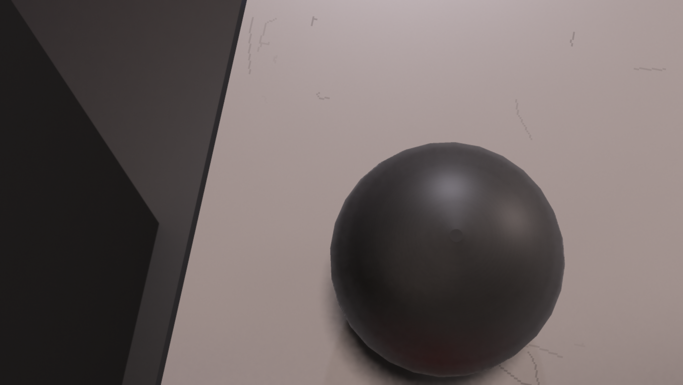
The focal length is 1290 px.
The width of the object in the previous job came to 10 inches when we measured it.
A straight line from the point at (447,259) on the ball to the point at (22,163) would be 22 inches long.
